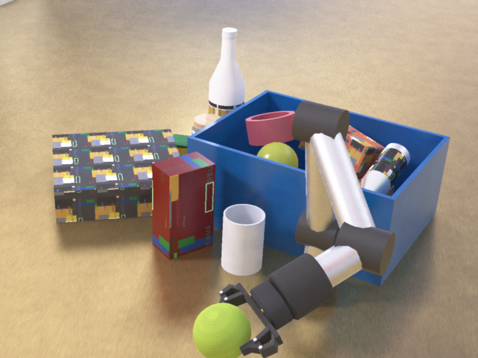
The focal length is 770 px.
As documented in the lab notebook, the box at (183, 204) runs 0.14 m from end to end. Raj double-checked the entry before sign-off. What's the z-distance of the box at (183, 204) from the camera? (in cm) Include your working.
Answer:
Physical size ≈ 14.0 cm, as given
Endpoints: (183, 155), (183, 255)
Size in pixels = 255 − 155 = 100 px
Depth = focal length × physical size ÷ size in pixels = 770 × 14.0 ÷ 100 = 107.8 cm
